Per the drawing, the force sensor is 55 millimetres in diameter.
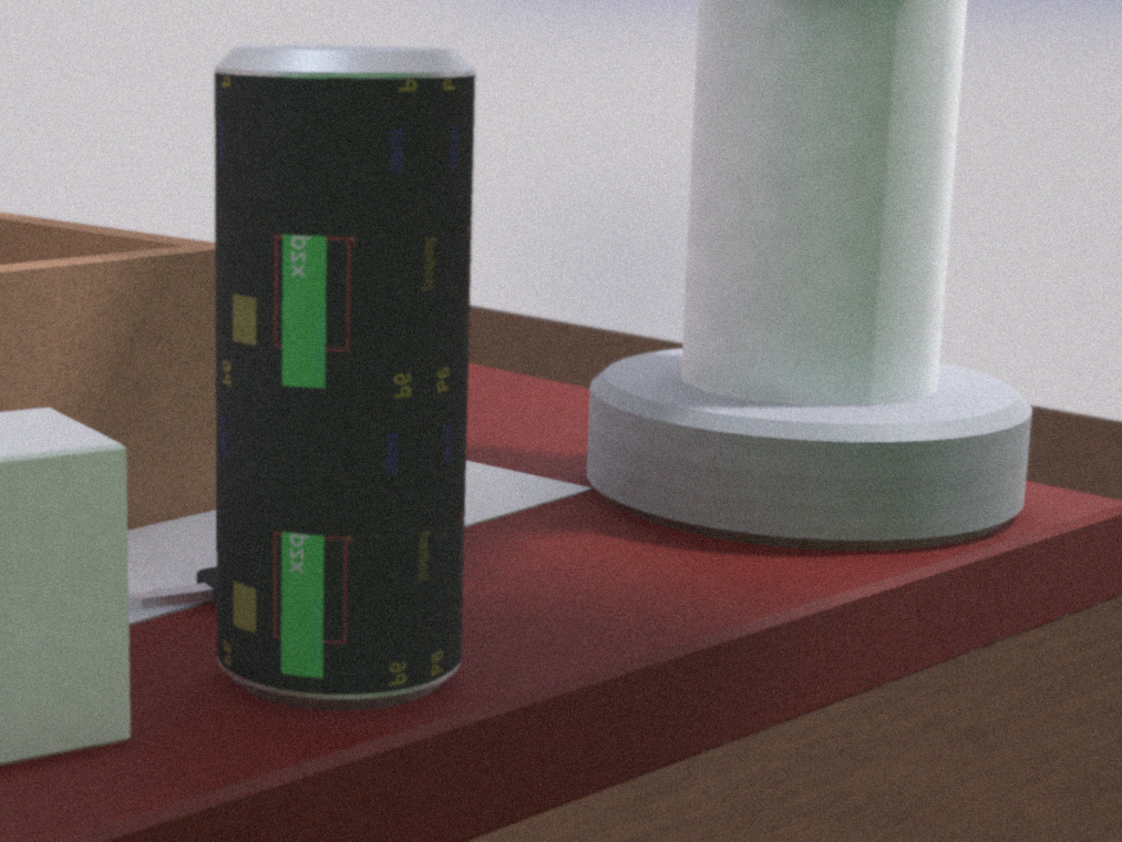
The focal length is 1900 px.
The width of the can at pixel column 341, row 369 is 51 millimetres.
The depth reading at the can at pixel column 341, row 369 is 373 millimetres.
